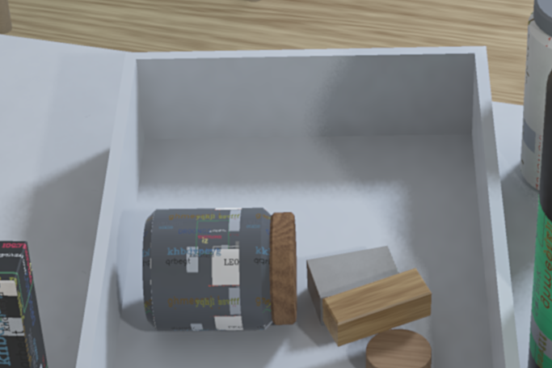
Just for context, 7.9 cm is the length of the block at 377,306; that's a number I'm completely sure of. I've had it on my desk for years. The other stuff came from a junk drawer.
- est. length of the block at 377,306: 7.9 cm.
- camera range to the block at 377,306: 131.3 cm.
